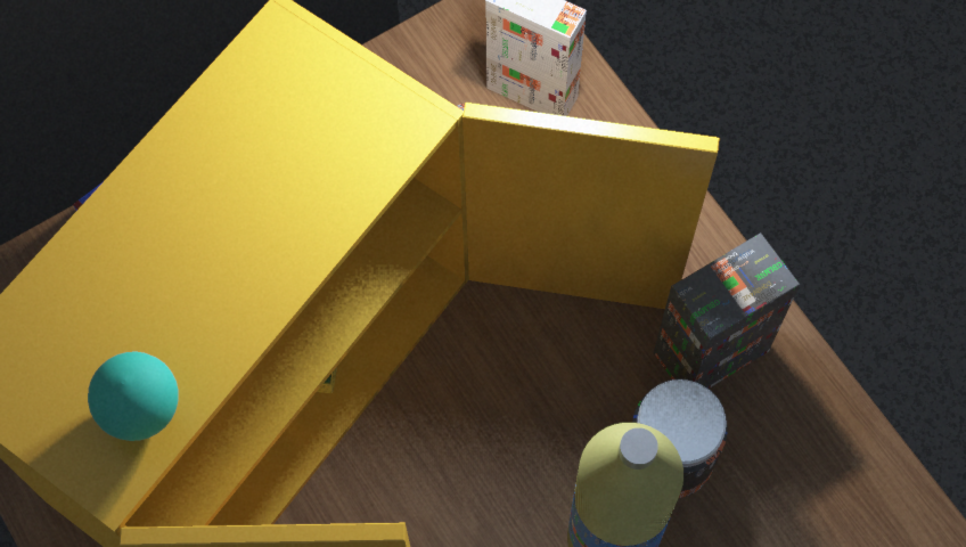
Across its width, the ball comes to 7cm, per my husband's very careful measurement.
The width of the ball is 7cm.
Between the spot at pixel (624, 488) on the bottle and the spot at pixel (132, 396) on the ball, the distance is 43cm.
